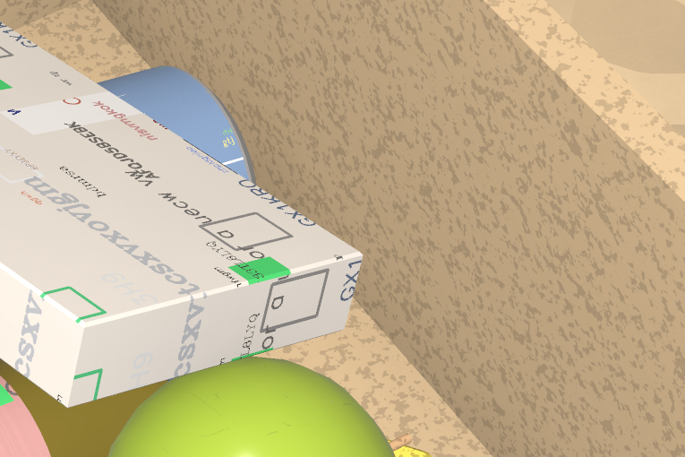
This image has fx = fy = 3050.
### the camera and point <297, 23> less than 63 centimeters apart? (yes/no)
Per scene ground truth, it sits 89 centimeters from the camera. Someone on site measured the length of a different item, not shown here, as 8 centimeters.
no

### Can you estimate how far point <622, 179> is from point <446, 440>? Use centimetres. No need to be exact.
approximately 16 centimeters

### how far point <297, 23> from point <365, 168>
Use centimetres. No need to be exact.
approximately 5 centimeters

